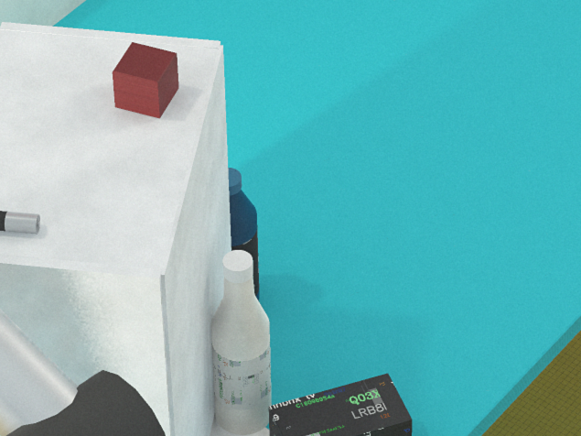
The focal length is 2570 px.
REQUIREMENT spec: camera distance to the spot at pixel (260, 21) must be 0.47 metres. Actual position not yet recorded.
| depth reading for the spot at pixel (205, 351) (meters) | 2.61 |
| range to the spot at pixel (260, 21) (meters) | 3.19 |
